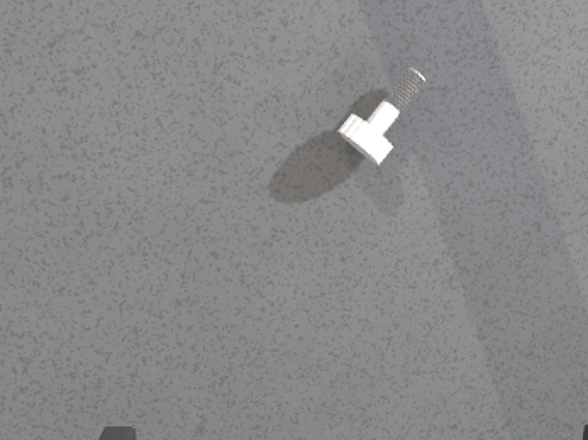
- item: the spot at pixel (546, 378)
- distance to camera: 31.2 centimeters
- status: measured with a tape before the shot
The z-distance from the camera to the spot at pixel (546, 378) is 31.2 centimeters.
